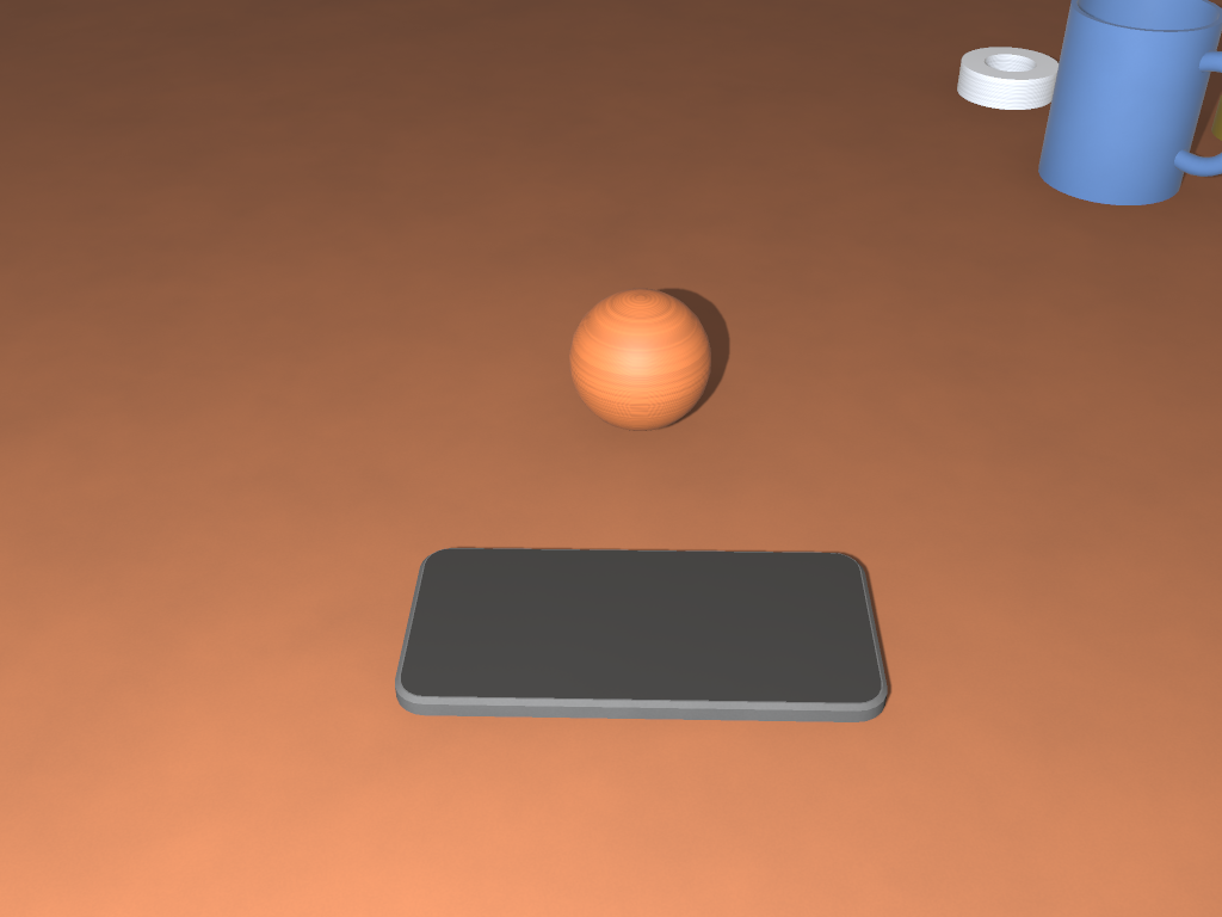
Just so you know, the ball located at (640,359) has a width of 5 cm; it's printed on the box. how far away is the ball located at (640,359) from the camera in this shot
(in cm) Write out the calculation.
True size ≈ 5.0 cm, as given
Edge pixels: (569, 359), (710, 359)
Size in pixels = 710 - 569 = 141 px
Focal length ≈ 1310 px
Distance = focal length × true size / size in pixels = 1310 × 5.0 / 141 = 46.5 cm
